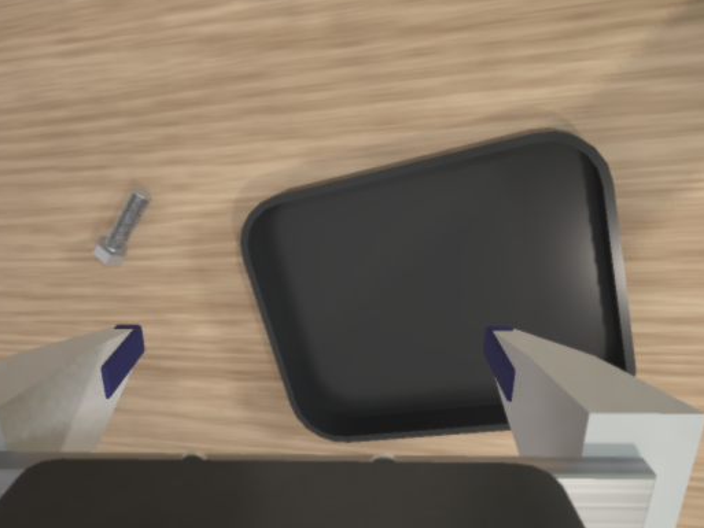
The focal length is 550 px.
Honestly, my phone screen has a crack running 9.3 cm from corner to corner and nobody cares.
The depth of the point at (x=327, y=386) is 48 cm.
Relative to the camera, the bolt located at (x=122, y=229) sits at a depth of 46 cm.
